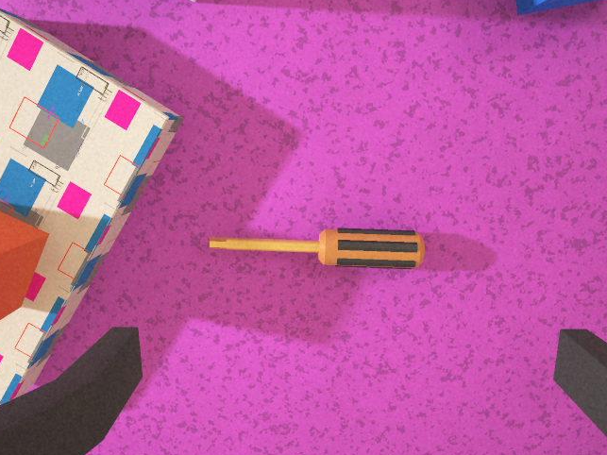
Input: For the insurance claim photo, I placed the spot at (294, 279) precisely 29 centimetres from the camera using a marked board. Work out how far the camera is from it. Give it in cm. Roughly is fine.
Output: 29
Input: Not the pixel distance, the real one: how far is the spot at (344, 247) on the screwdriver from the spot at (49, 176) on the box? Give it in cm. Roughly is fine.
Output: 16
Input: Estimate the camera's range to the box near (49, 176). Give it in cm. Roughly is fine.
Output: 24
